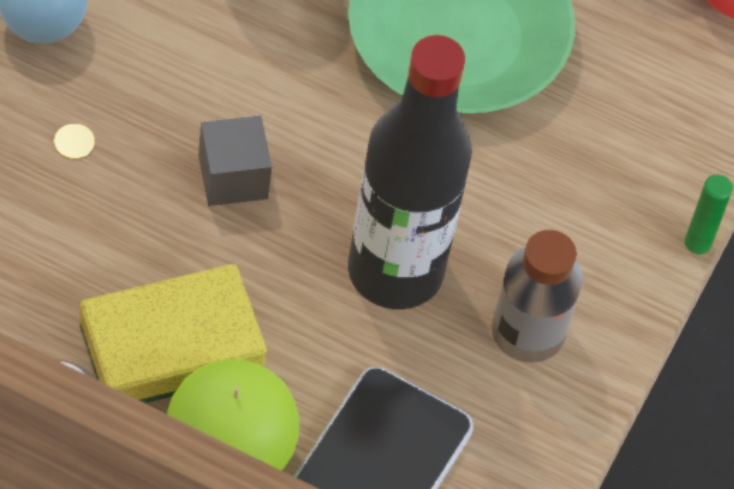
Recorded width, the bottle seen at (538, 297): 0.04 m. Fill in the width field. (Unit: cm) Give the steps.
Real size ≈ 4.0 cm, as given
So the width is 4.0 cm.
